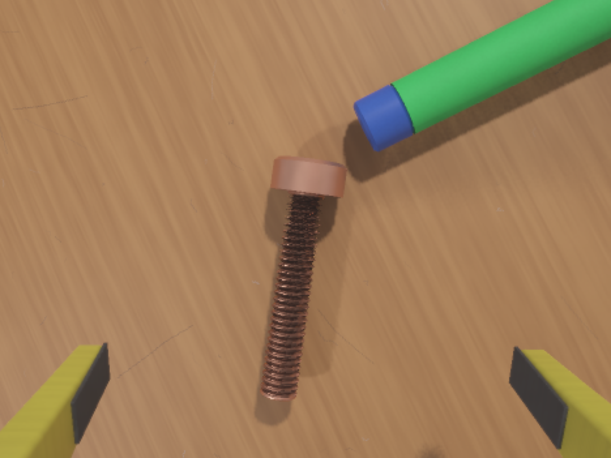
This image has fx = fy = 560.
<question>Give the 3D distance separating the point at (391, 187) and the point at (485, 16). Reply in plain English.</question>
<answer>Just about 6 centimetres.</answer>
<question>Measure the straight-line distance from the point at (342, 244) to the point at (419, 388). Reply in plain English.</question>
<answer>About 5.2 centimetres apart.</answer>
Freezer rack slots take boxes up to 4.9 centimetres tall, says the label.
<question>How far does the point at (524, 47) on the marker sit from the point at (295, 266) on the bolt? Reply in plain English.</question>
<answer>Looks like 9 centimetres.</answer>
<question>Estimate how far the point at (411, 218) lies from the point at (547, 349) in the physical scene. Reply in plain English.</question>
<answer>Just about 5.7 centimetres.</answer>
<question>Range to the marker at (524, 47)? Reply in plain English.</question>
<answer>I'd say 16 centimetres.</answer>
